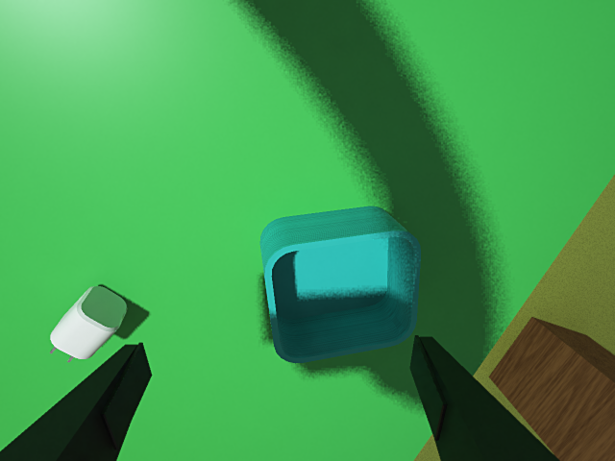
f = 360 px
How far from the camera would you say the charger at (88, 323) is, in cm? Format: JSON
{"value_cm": 23}

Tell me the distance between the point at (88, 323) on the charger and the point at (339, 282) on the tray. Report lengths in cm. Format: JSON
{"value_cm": 17.8}

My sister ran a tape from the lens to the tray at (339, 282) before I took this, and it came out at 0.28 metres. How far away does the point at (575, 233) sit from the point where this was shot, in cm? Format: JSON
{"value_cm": 147}

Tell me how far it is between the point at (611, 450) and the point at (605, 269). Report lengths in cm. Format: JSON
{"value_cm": 73.6}

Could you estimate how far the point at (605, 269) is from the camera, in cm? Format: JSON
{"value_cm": 157.7}

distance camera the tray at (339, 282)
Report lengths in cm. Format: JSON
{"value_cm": 28}

